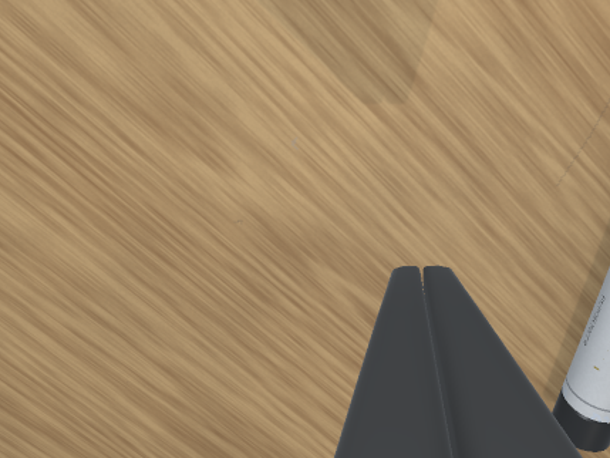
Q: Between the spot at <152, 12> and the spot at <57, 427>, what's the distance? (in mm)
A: 142 millimetres
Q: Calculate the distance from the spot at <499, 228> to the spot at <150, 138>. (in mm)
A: 96 millimetres
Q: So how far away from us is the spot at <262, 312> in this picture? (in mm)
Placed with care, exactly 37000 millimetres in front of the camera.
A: 37000 millimetres can't be right. It looks like about 186 millimetres.
